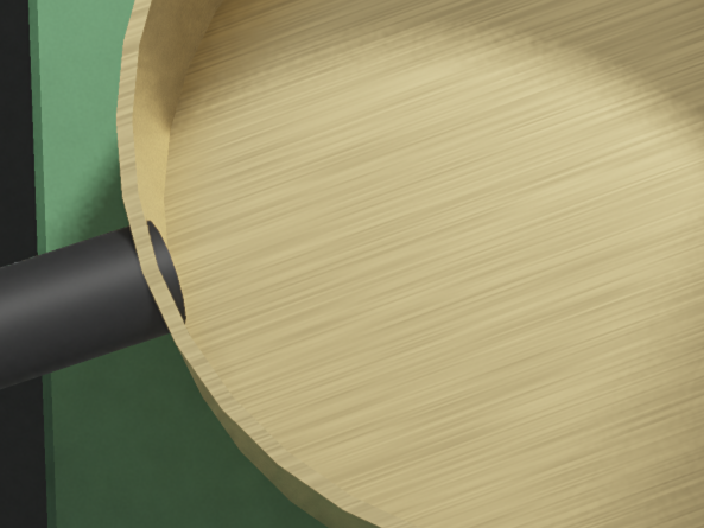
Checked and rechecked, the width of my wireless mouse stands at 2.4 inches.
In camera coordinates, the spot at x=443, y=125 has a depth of 34.8 inches.
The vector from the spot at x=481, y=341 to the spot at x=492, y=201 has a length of 1.2 inches.
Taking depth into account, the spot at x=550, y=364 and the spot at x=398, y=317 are 1.3 inches apart.
